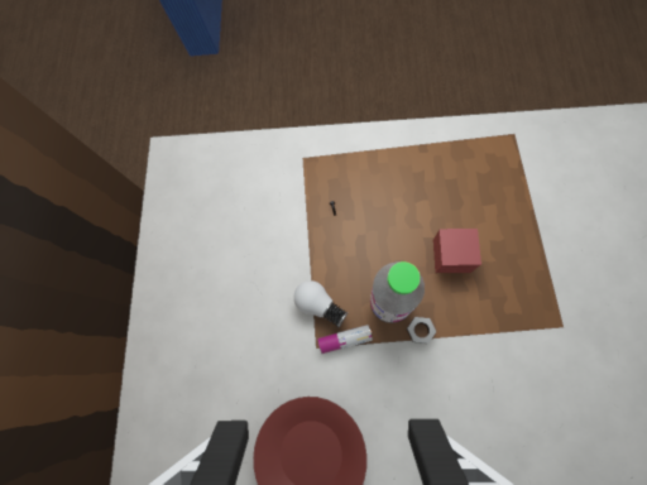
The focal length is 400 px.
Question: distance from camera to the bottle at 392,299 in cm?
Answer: Depth: 41.1 cm.

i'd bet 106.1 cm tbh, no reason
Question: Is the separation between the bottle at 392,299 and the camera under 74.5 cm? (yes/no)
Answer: Yes

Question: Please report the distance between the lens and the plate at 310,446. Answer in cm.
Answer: 50.2 cm.

